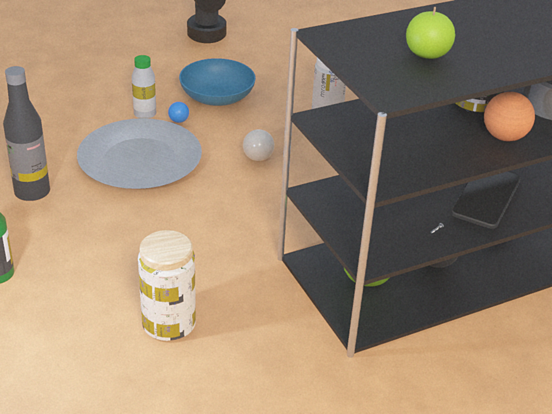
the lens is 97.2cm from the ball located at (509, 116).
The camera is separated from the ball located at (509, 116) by 97.2cm.
